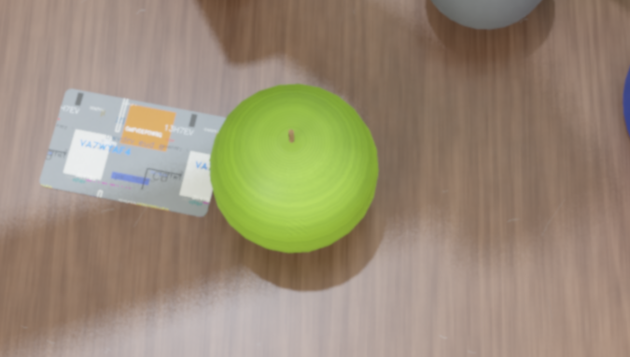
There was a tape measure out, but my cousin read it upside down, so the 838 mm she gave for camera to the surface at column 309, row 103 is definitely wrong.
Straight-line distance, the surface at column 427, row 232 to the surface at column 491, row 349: 66 mm.
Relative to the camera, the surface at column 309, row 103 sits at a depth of 554 mm.
